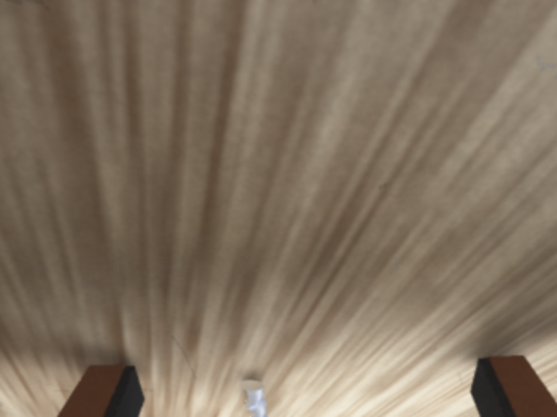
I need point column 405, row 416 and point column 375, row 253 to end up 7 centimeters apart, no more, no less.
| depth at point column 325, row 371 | 10 centimeters. |
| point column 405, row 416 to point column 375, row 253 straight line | 9 centimeters. |
